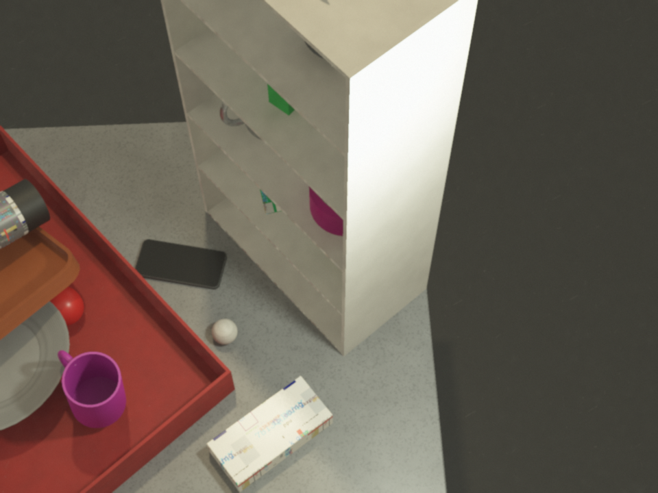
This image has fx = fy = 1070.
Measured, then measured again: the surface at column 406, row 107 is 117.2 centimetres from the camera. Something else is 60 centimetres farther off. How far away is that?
177.2 centimetres.

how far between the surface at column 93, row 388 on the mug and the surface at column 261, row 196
38.1 centimetres.

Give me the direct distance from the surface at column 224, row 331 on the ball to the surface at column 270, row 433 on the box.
17.9 centimetres.

